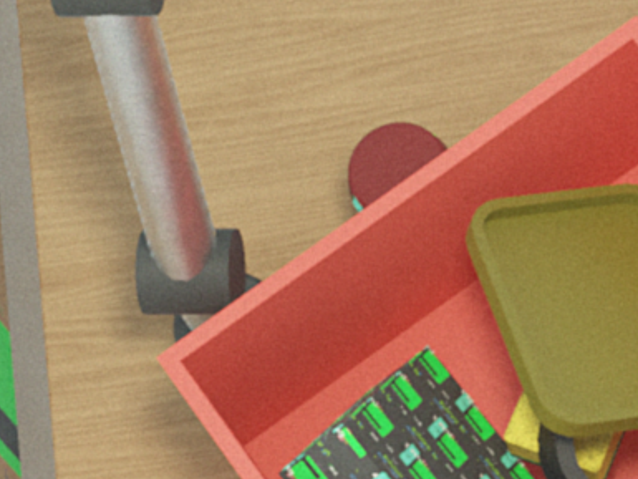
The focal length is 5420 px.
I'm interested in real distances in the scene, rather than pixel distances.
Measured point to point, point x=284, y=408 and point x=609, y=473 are 0.24 m apart.
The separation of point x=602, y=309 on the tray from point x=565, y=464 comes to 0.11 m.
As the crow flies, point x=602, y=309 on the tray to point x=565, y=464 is 0.11 m.
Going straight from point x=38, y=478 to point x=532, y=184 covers 1.08 m.
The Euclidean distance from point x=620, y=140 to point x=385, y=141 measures 0.17 m.
